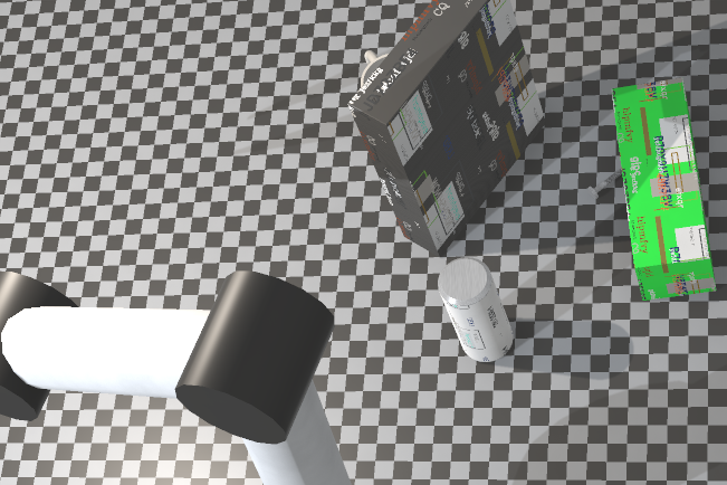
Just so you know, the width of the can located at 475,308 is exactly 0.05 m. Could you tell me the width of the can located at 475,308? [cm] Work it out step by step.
True size = 5.0 cm (as stated)
Answer: 5.0 cm
